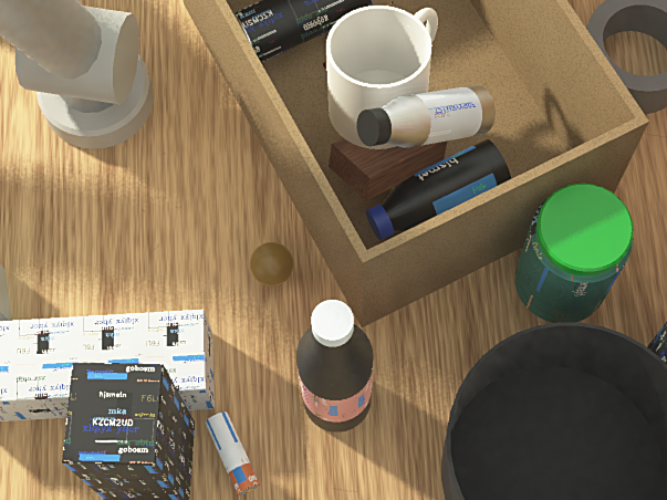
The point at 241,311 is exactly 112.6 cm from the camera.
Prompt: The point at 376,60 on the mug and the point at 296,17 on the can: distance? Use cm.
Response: Roughly 9.9cm

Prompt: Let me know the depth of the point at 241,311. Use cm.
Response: 112.6cm

